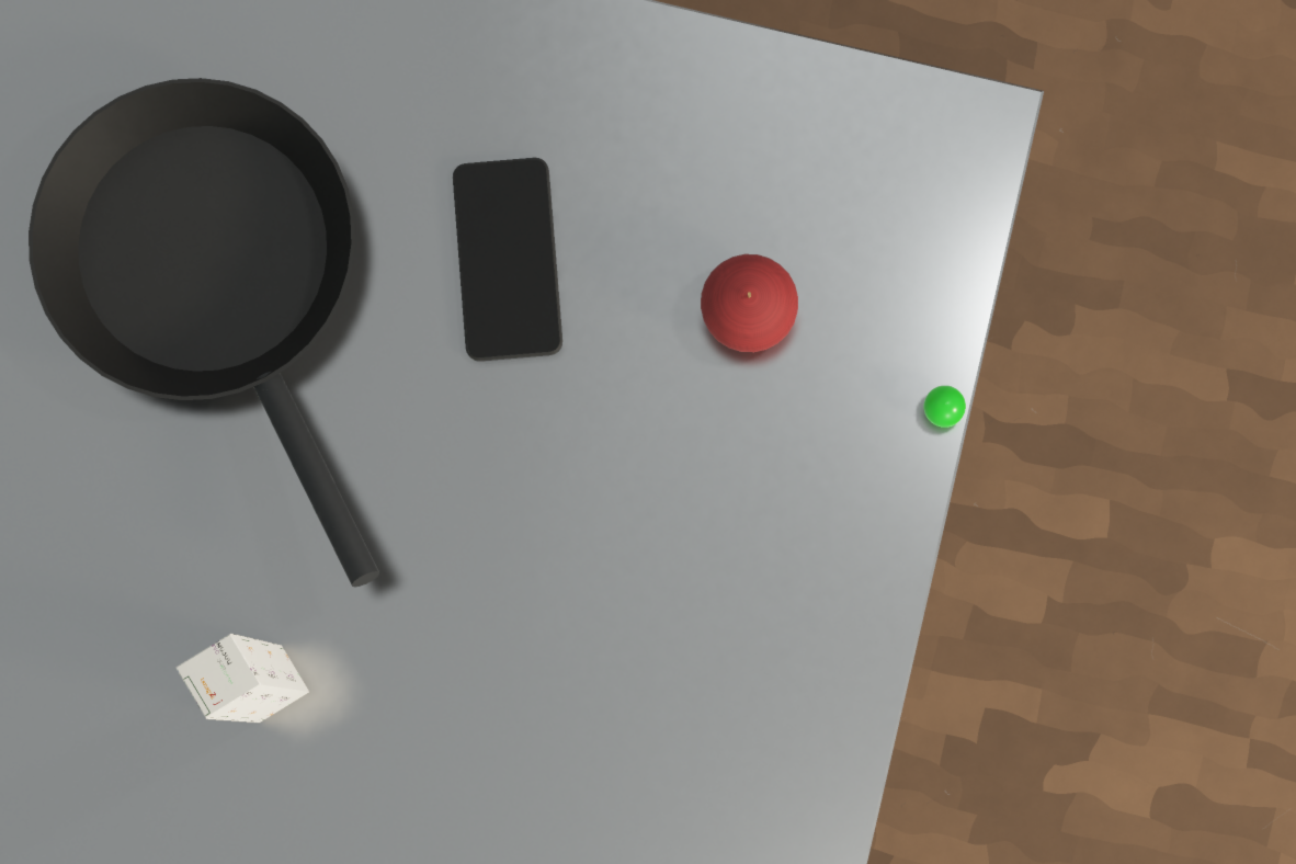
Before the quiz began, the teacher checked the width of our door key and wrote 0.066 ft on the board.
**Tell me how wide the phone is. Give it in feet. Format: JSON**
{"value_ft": 0.2}

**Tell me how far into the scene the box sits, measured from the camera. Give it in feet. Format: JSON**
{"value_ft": 6.3}

